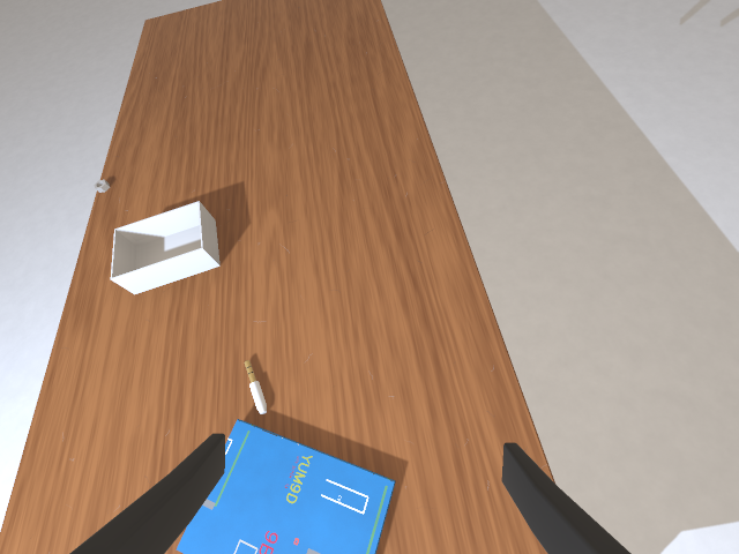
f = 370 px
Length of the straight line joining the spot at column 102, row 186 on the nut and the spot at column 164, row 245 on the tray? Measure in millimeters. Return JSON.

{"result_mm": 198}

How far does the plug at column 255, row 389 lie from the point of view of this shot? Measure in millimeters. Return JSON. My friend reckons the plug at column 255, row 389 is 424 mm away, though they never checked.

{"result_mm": 417}

